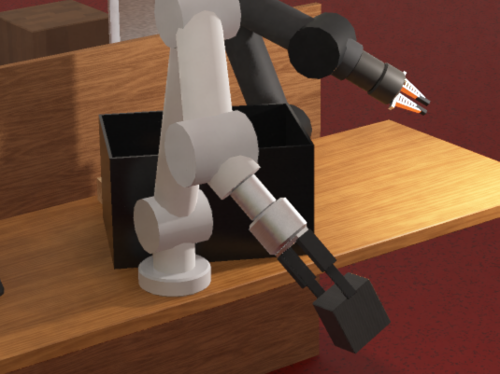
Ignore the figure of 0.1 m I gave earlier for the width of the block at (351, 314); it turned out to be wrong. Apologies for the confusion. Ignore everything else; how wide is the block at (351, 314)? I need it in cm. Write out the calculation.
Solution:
Depth ≈ 240.0 cm
Edge pixels: (328, 333), (375, 292)
Size in the image = √((375 − 328)² + (333 − 292)²) = 62 px
Focal length ≈ 1600 px
Real size = depth × size in the image ÷ focal length = 240.0 × 62 ÷ 1600 = 9.3 cm
